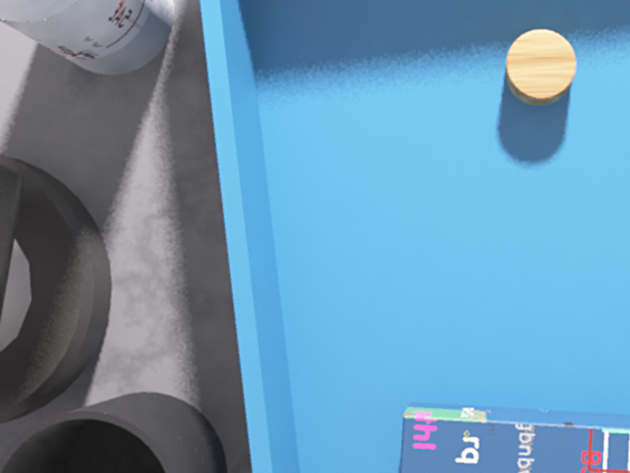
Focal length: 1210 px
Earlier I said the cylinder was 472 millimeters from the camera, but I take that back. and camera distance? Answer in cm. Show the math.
Actual span ≈ 3.2 cm
Edges: (508, 52), (570, 83)
Span in pixels = √((570 - 508)² + (83 - 52)²) = 69 px
Distance = focal length · actual span / span in pixels = 1210 · 3.2 / 69 = 56.1 cm
